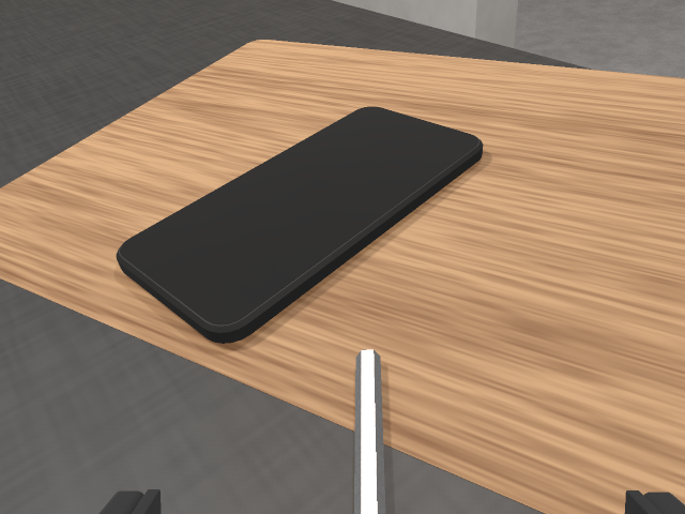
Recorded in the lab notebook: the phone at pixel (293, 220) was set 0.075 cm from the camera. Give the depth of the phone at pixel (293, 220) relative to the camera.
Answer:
That 0.075 cm doesn't fit this picture. I'd estimate 21.9 cm.
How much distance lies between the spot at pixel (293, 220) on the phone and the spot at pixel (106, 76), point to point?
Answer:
24.9 cm
